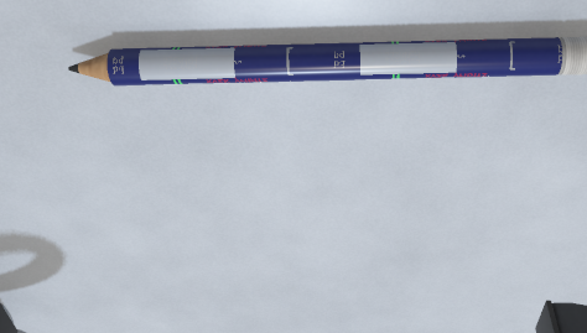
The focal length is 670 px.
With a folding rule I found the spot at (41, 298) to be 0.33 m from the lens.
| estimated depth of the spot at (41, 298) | 0.33 m |
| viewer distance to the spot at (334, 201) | 0.267 m |
